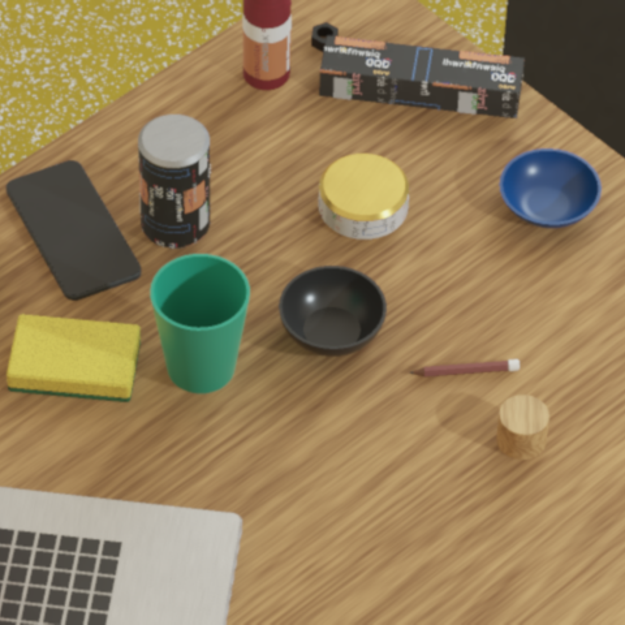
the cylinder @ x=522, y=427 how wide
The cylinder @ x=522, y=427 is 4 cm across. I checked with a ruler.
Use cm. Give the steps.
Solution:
Actual size ≈ 4.0 cm, as given
So the width is 4.0 cm.
